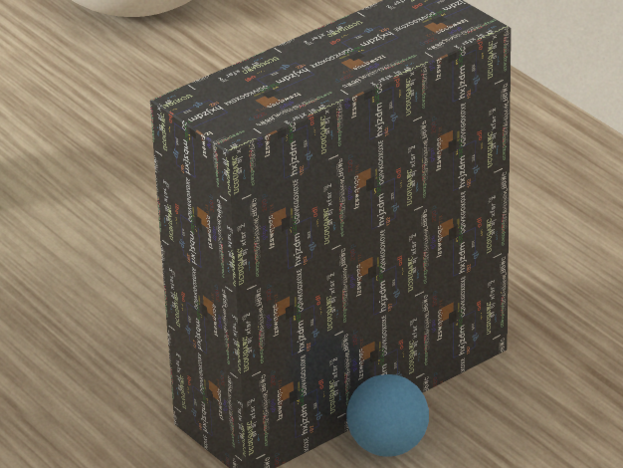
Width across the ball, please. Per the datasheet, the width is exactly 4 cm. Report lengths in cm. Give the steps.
Actual size = 4.0 cm (as stated)
No estimate is needed, so the answer is 4.0 cm.
